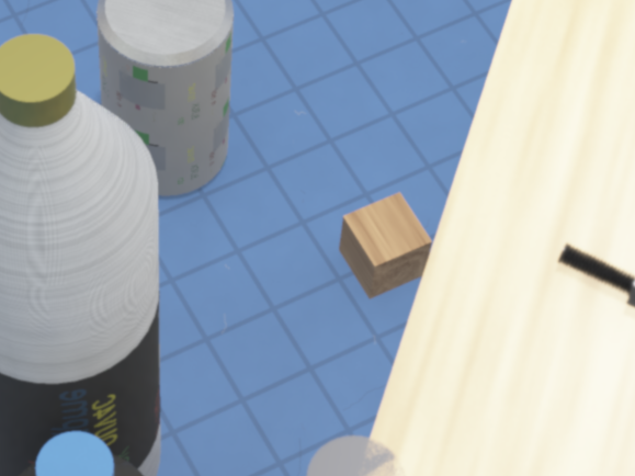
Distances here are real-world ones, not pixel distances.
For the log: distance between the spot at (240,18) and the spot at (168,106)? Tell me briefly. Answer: approx 15.3 cm
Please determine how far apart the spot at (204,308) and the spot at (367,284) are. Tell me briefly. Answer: Straight line: 8.3 cm.
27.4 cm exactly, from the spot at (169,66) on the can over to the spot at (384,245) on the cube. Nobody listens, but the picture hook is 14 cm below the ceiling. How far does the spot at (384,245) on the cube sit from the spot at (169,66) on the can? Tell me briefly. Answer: It comes to 27.4 cm.
